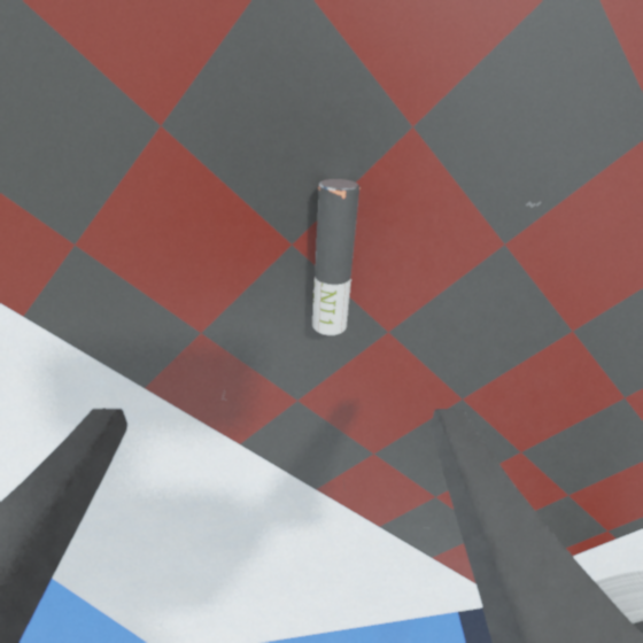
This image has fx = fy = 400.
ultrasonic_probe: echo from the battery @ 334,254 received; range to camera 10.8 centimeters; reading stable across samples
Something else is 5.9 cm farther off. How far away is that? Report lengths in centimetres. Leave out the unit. 16.7
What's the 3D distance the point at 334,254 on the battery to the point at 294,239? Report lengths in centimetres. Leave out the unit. 1.5
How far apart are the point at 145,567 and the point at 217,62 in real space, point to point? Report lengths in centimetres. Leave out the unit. 24.4
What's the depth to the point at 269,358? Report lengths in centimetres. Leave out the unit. 14.1
